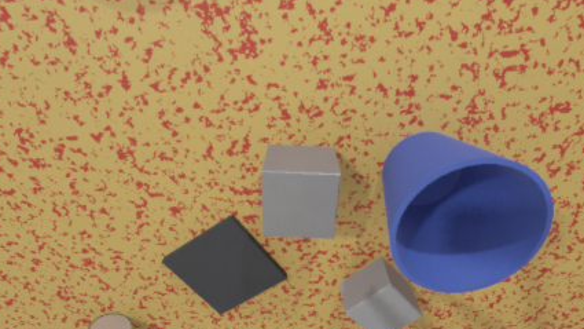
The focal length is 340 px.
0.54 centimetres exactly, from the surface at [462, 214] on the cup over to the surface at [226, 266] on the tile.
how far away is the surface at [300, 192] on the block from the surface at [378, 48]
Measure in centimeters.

9.6 centimetres

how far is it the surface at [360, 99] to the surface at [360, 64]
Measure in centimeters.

2.1 centimetres

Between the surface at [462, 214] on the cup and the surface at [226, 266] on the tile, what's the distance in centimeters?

I think there's been a mix-up: it looks like 17.4 centimetres, not 0.54 centimetres.

